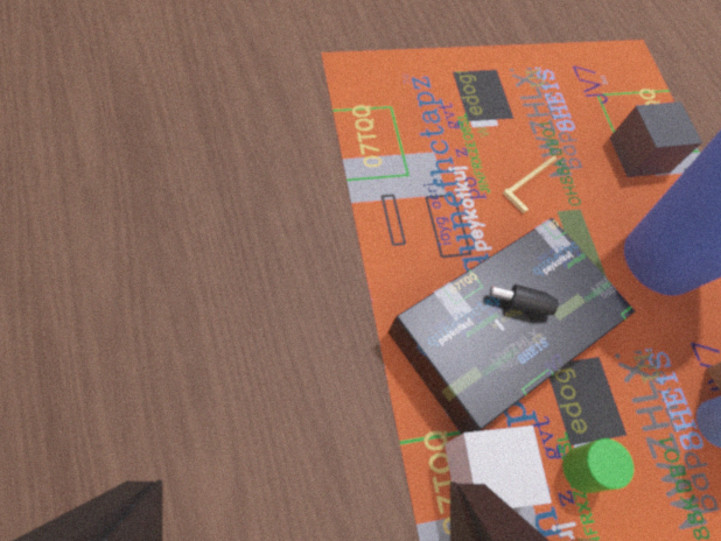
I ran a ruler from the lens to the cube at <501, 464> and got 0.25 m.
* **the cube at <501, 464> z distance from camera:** 0.25 m
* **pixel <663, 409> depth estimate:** 0.31 m
